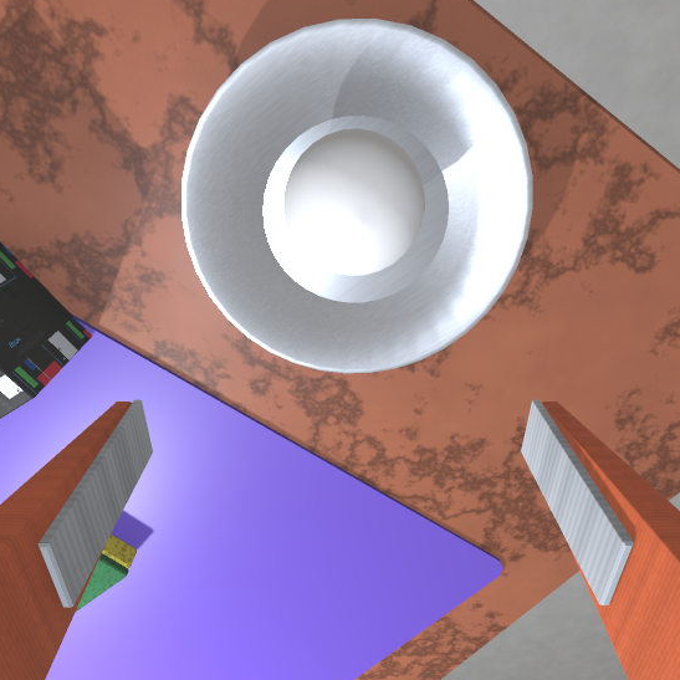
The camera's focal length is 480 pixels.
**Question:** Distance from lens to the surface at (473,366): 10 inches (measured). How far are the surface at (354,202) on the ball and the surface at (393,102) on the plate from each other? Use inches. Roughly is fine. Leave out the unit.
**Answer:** 2

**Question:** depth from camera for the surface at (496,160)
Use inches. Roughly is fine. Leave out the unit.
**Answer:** 8

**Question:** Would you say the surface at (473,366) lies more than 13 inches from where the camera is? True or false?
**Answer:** false

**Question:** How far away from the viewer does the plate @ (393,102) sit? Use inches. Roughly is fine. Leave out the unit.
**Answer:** 7

